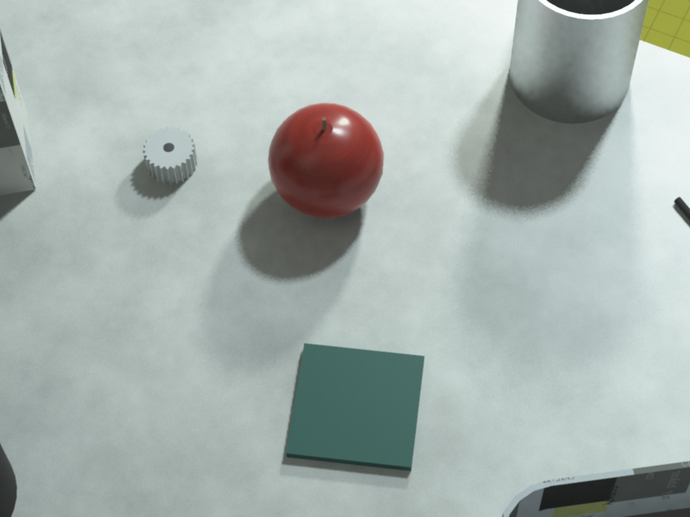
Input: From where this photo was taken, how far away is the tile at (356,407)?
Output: 917mm
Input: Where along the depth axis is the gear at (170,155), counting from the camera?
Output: 1002mm
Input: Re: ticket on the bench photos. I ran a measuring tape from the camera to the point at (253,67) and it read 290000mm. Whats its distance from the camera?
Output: About 1063mm, going by the photo. Is 290000mm a typo?
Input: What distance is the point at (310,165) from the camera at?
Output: 943mm
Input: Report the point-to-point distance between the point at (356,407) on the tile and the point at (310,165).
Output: 152mm
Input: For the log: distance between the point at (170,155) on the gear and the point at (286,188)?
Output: 93mm
